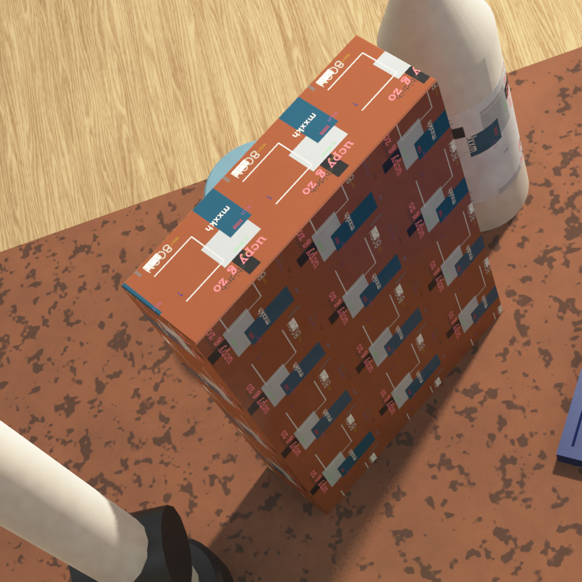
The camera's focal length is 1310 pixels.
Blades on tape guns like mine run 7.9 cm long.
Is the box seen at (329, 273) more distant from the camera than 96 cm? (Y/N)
N
